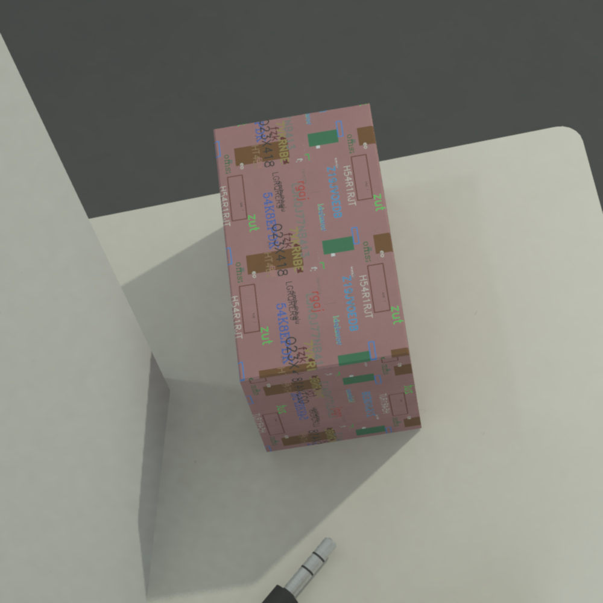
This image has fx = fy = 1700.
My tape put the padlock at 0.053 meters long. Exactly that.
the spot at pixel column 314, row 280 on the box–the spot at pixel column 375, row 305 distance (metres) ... 0.029
